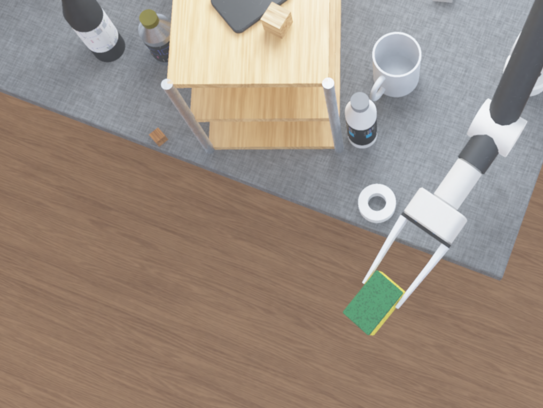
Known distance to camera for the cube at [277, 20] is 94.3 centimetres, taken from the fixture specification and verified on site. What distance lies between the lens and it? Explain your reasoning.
Depth: about 94.3 cm (given)
So the depth is 94.3 cm.
